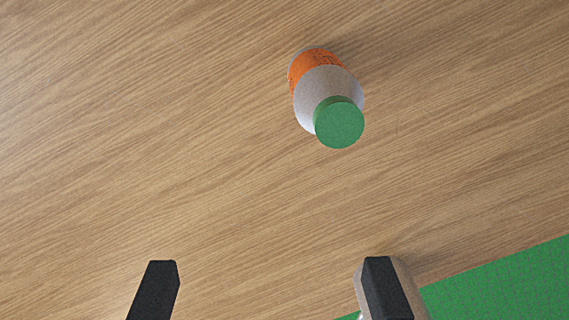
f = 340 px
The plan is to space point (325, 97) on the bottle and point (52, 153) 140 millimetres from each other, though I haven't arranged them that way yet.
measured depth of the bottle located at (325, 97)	209 millimetres
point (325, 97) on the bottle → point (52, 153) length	298 millimetres
